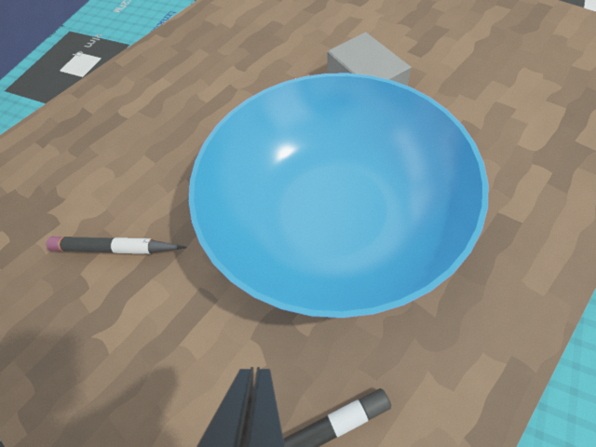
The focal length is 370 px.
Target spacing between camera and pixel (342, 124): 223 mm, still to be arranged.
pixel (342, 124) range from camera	272 mm.
